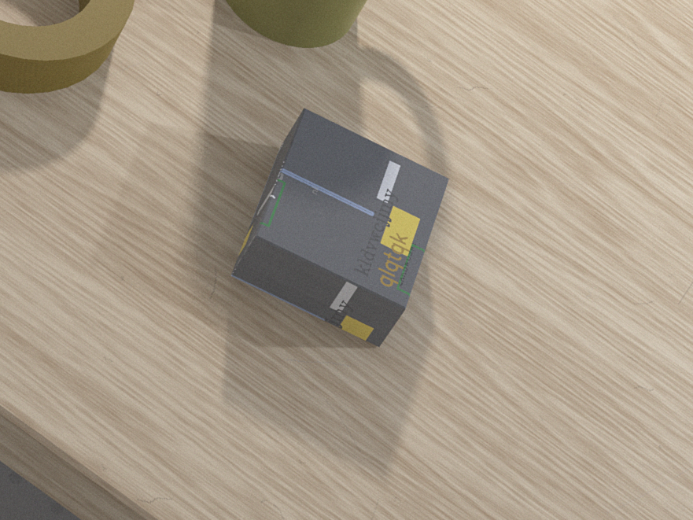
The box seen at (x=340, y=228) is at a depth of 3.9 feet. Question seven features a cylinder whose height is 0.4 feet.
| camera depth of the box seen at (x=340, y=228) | 3.9 feet |
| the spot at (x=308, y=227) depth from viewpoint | 3.9 feet |
